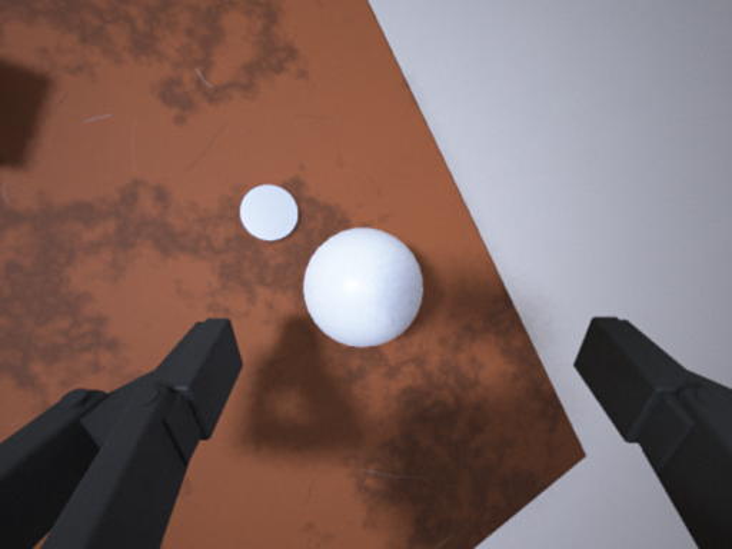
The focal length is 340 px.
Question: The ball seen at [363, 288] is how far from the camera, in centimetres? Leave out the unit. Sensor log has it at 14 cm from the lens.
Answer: 14

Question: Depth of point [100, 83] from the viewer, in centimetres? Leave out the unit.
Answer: 16.9

